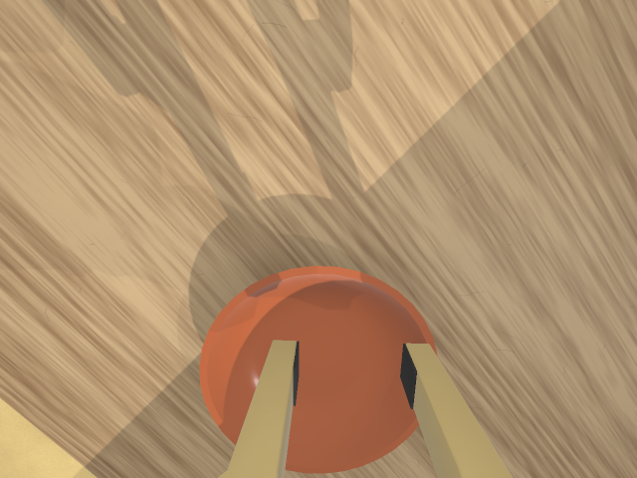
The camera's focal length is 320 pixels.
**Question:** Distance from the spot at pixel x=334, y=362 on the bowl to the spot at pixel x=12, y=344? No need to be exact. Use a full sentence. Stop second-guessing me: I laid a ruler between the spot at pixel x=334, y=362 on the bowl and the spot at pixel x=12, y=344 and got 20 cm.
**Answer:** As the crow flies, the spot at pixel x=334, y=362 on the bowl to the spot at pixel x=12, y=344 is 20 cm.

